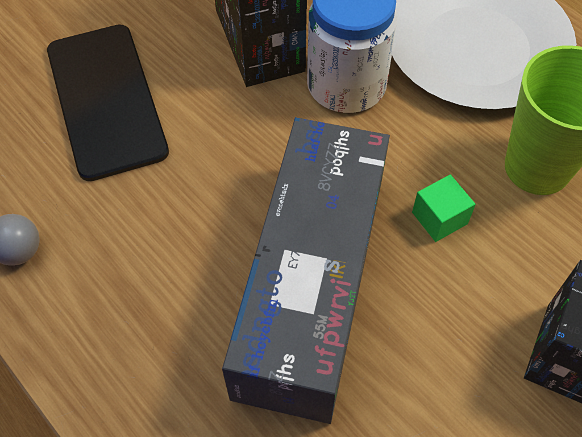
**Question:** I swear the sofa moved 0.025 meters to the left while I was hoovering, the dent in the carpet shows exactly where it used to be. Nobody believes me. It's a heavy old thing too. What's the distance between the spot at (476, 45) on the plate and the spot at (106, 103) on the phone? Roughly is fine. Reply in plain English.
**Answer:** The distance is about 0.34 meters.

